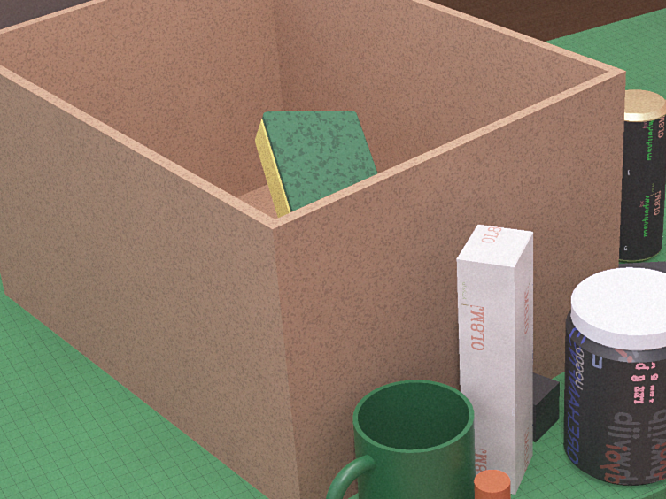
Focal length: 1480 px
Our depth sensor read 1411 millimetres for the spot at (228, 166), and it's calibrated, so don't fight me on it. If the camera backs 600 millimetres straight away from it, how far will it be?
2011 millimetres

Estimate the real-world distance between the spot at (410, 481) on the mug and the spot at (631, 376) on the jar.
163 millimetres

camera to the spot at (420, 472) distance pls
946 millimetres

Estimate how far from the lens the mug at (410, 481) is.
950 millimetres

